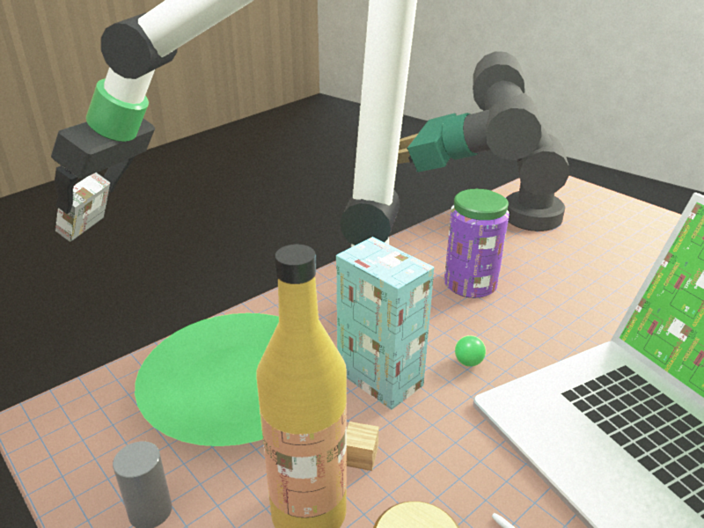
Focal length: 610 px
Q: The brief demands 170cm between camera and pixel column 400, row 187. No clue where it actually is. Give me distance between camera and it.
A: 329cm.
